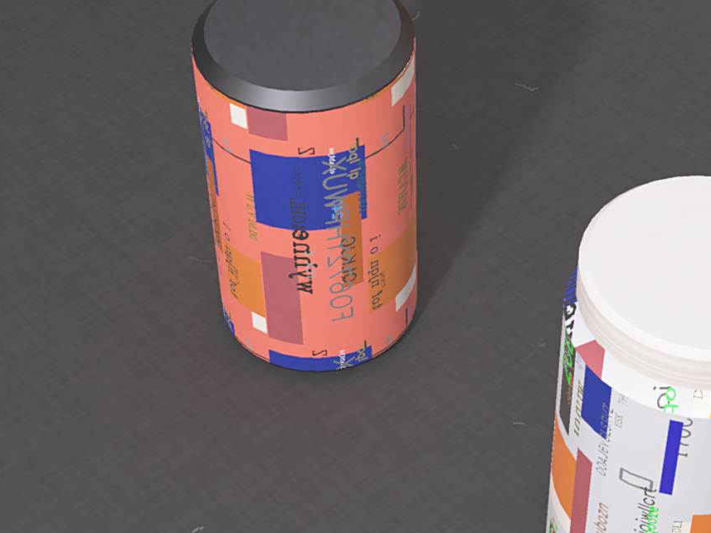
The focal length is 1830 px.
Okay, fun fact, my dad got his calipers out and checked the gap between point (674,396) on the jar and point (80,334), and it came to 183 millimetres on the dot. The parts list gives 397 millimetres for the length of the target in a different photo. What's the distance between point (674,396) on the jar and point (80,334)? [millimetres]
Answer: 183 millimetres.
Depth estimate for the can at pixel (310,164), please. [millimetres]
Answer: 402 millimetres.
